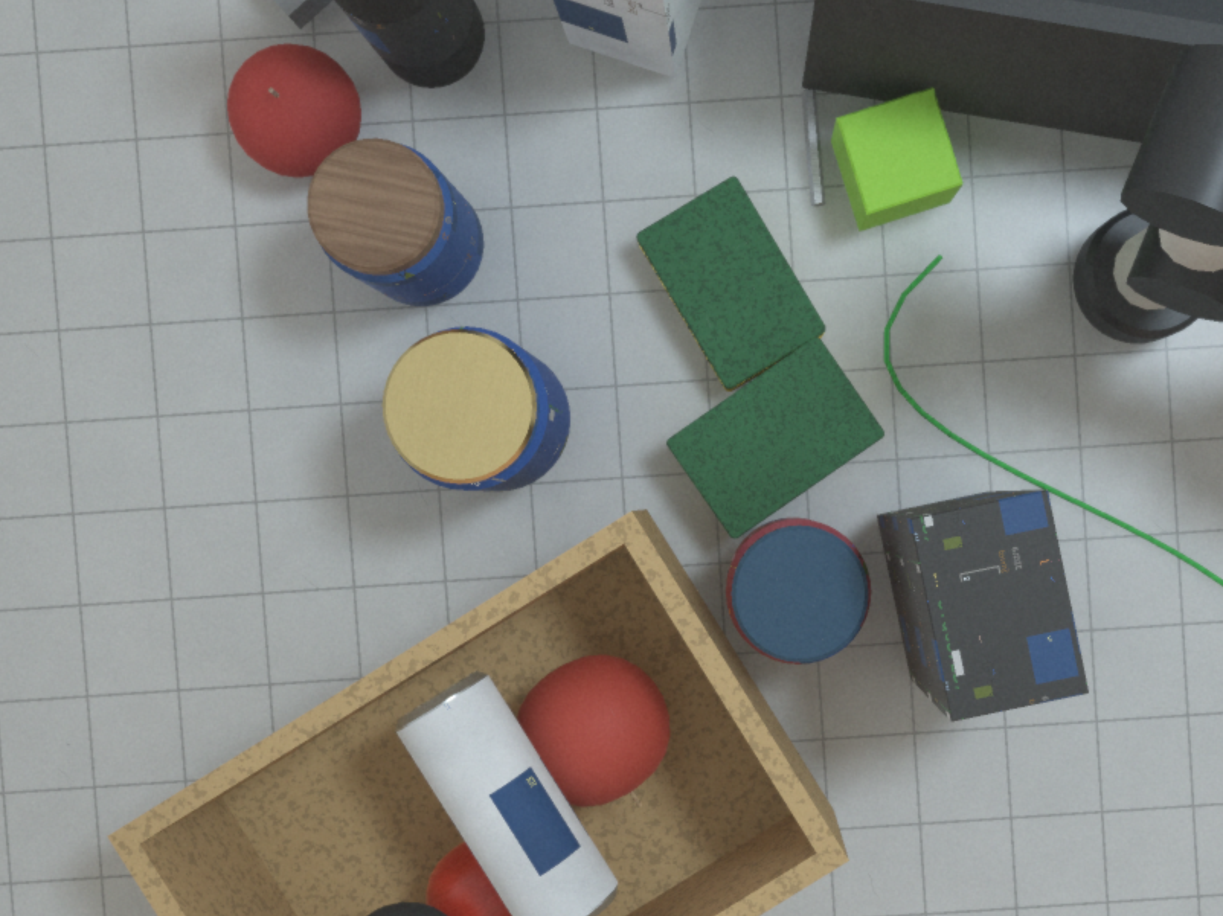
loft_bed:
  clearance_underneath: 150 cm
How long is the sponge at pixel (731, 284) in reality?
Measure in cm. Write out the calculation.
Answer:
Depth ~ 82.0 cm
Edges: (684, 204), (777, 361)
Span in pixels = sqrt((777 - 684)**2 + (361 - 204)**2) = 182 px
Focal length ~ 1520 px
True span = depth * span in pixels / focal length = 82.0 * 182 / 1520 = 9.8 cm
